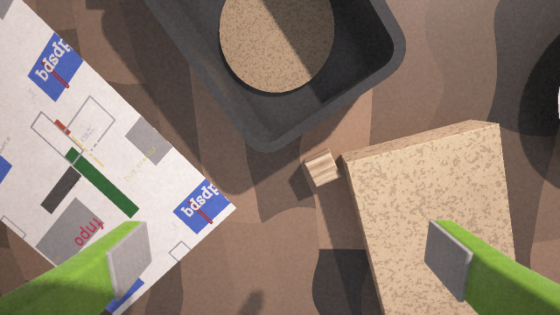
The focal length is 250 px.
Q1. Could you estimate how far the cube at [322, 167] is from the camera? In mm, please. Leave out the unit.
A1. 194

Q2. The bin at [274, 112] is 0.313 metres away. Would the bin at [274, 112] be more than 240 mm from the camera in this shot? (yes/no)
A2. Yes

